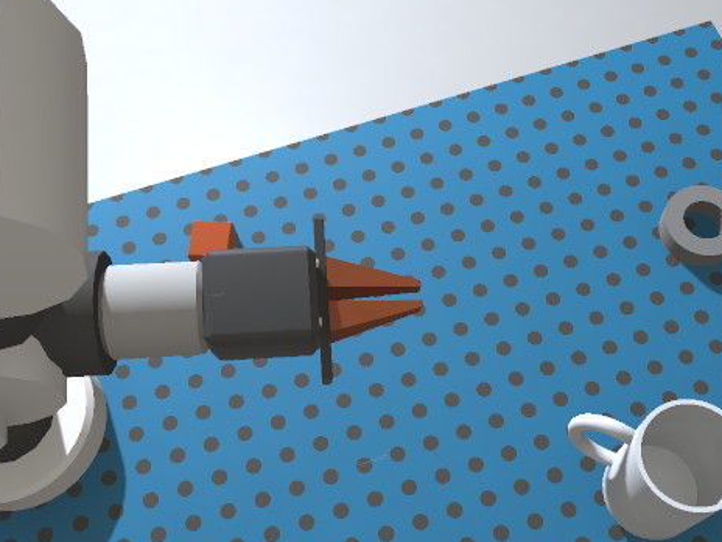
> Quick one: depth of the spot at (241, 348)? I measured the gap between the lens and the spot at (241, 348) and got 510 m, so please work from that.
About 510 mm, going by the photo. Is 510 m a typo?
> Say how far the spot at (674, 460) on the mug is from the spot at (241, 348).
313 mm
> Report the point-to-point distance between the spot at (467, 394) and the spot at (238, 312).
216 mm
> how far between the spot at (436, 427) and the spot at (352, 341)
89 mm
